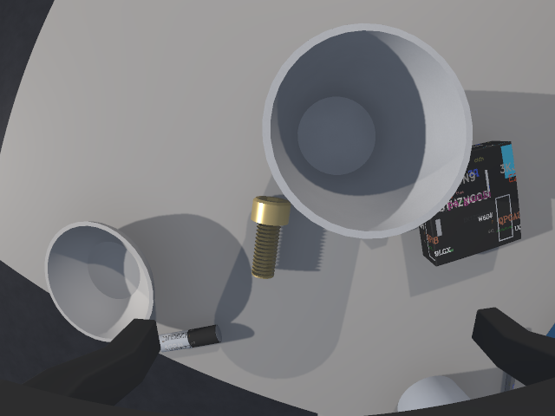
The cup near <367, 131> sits 0.227 m from the camera.
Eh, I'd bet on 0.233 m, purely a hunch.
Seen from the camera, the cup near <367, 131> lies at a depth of 0.227 m.
